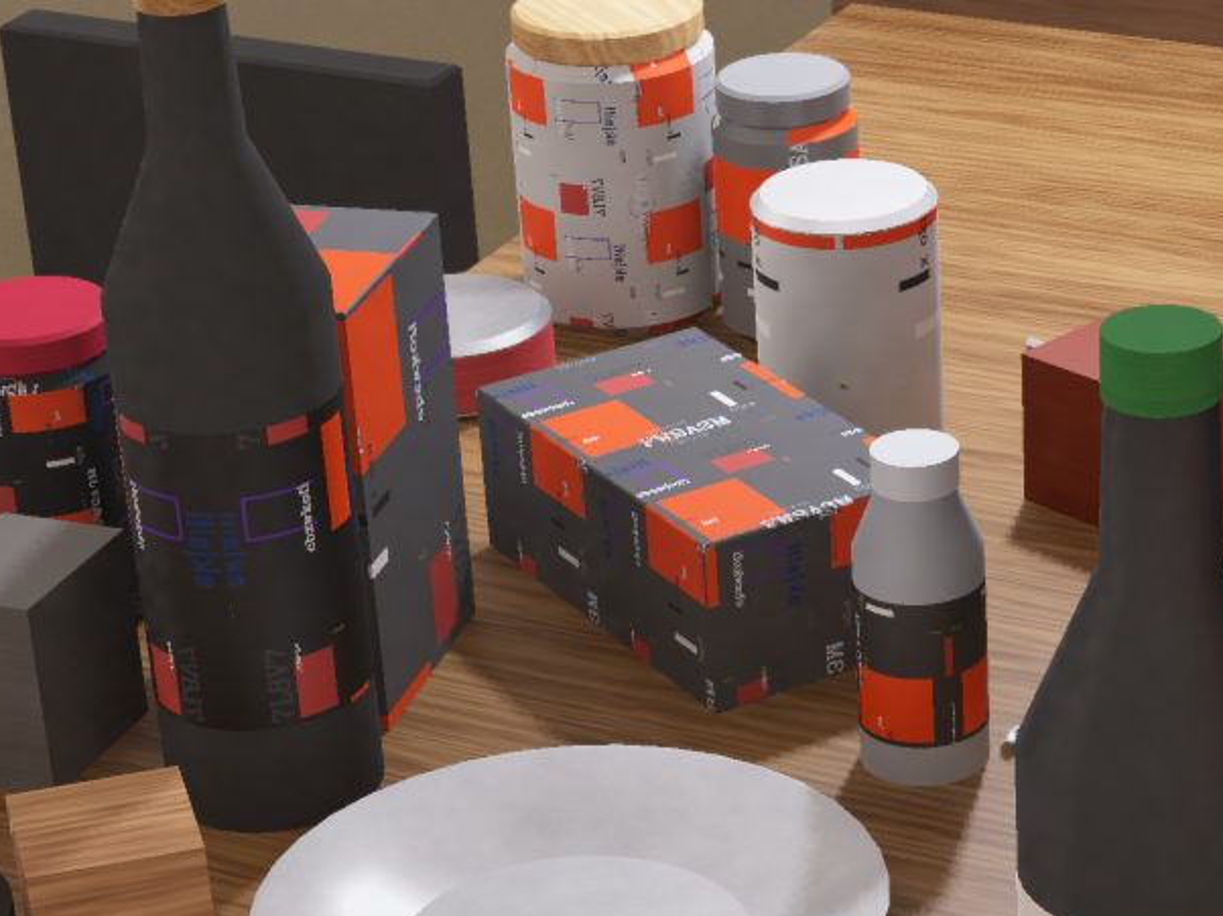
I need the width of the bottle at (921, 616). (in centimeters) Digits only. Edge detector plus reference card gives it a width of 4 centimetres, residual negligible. 4
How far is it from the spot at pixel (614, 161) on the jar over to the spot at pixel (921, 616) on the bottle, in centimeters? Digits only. 37
